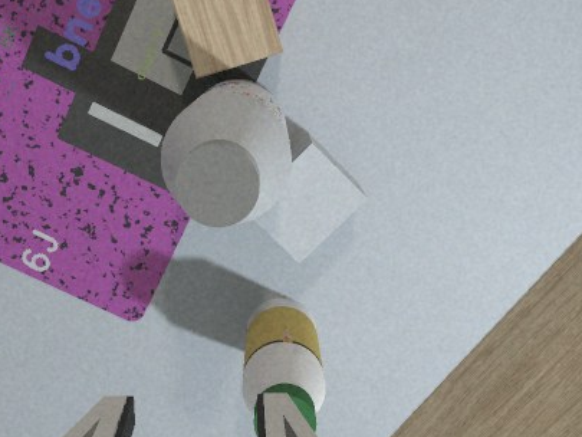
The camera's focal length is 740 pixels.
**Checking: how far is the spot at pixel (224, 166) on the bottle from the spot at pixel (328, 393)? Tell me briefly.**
Close to 26 centimeters.

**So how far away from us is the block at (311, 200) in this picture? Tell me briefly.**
40 centimeters.

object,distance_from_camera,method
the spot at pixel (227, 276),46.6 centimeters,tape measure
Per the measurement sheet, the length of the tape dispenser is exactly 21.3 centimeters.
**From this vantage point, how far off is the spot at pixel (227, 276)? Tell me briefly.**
According to the information above, 46.6 centimeters.

